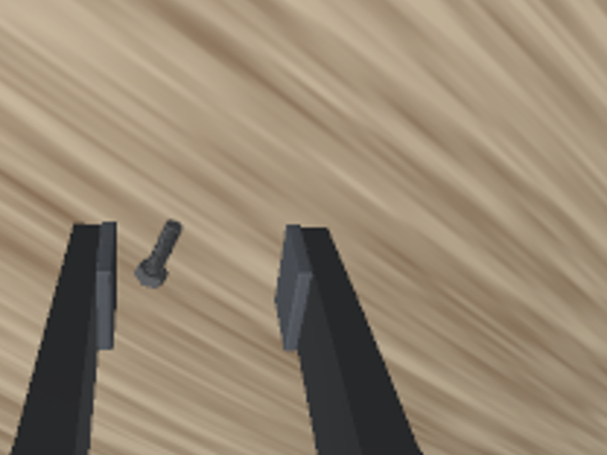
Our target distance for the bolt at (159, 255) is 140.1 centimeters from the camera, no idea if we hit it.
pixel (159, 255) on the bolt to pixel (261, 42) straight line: 6.4 centimeters.
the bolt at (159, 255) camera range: 19 centimeters.
